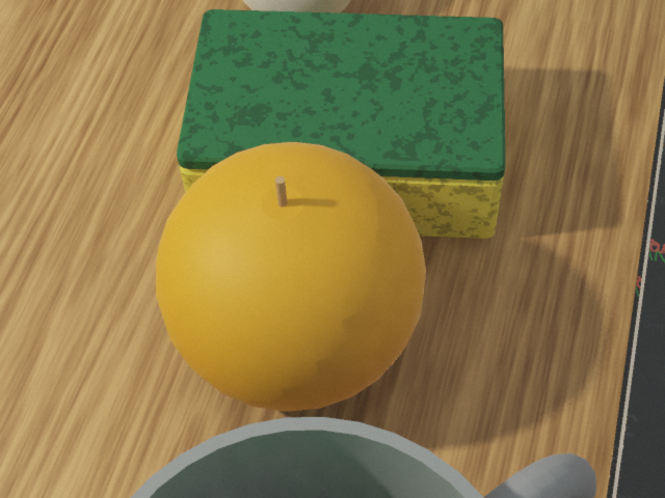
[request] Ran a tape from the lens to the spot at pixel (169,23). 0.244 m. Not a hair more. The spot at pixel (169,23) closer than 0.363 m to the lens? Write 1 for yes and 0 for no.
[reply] 1
